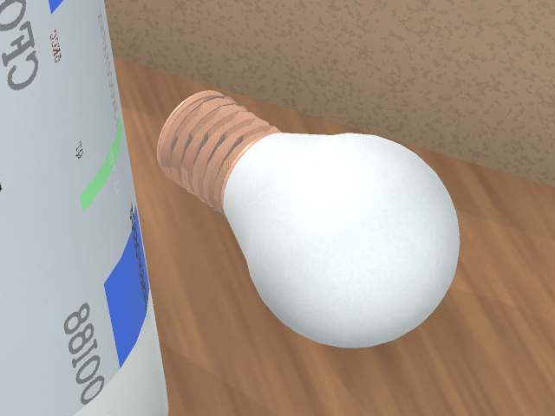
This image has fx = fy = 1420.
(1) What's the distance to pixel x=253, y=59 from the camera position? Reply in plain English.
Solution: Seen from the camera, pixel x=253, y=59 lies at a depth of 400 mm.
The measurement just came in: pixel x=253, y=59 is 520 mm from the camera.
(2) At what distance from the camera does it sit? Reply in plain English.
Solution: Relative to the camera, pixel x=253, y=59 sits at a depth of 520 mm.
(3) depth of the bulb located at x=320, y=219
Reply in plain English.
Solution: The camera is separated from the bulb located at x=320, y=219 by 399 mm.
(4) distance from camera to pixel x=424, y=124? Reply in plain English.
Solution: Pixel x=424, y=124 has a depth from the camera of 499 mm.
